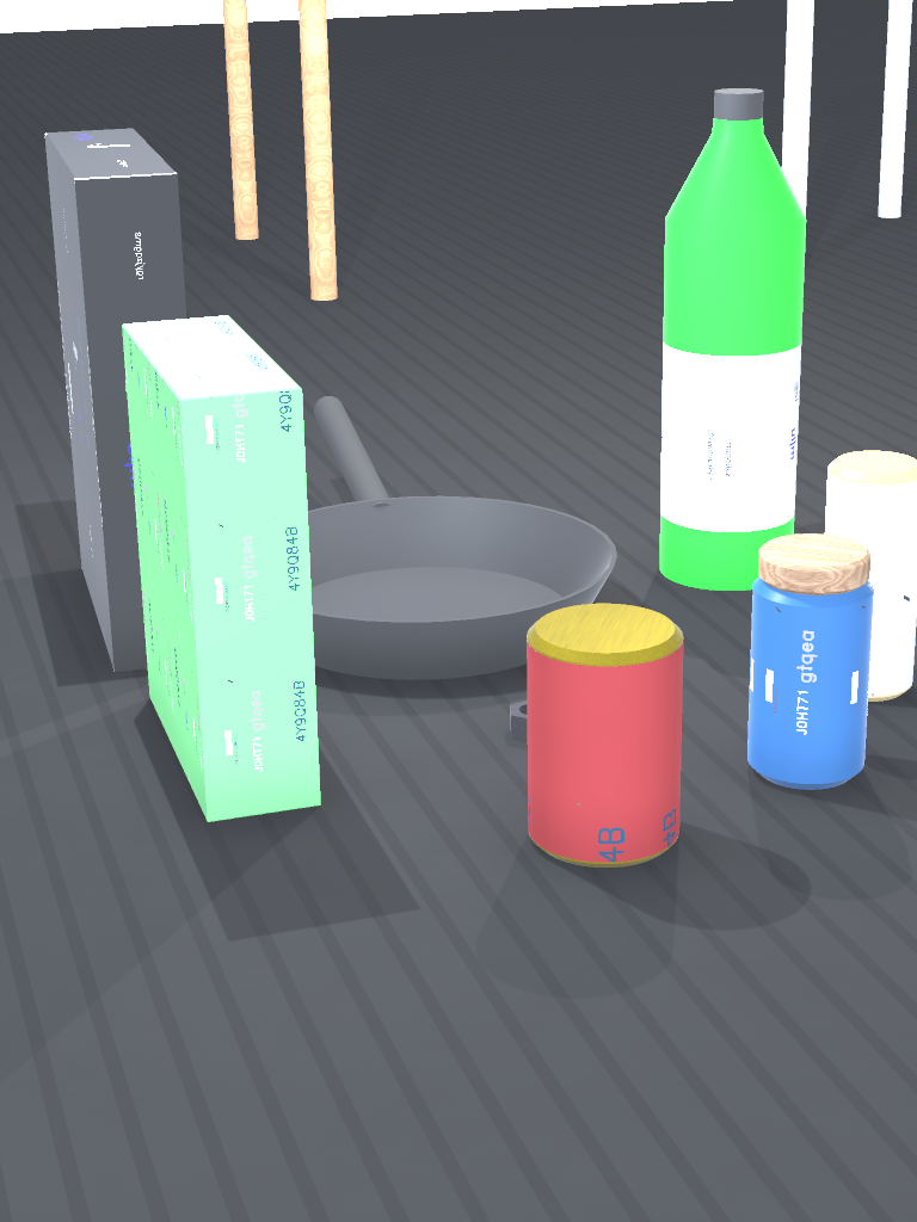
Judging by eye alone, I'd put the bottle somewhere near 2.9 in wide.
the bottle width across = 3.4 in
